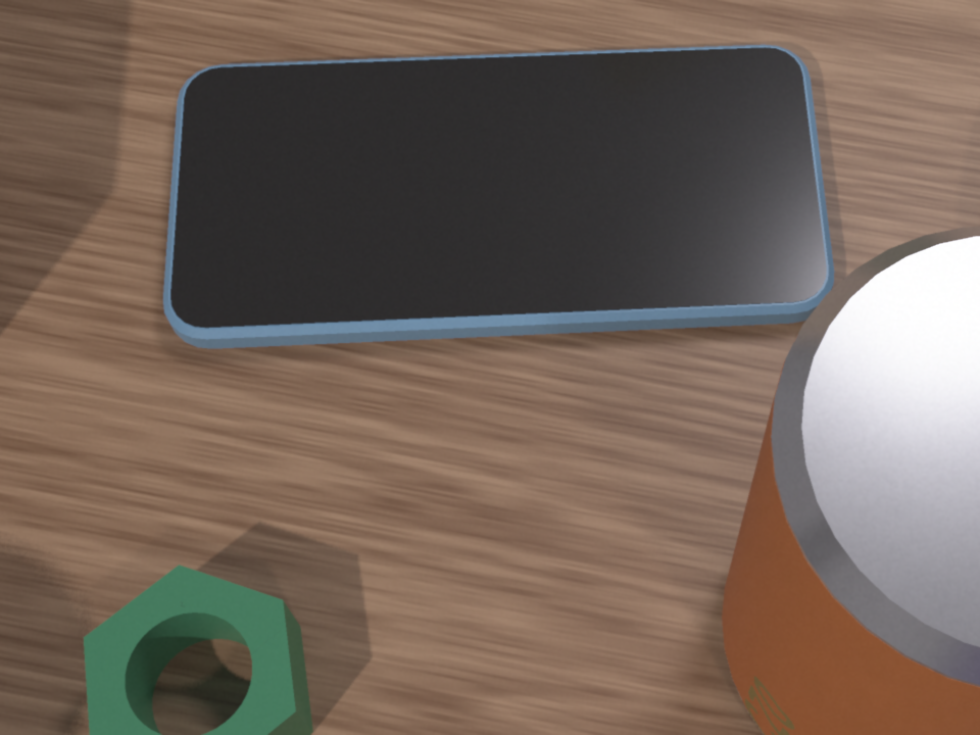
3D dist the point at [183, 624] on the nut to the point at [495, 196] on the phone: 0.117 m
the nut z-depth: 0.312 m
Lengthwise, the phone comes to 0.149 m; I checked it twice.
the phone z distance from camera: 0.359 m
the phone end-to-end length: 0.149 m
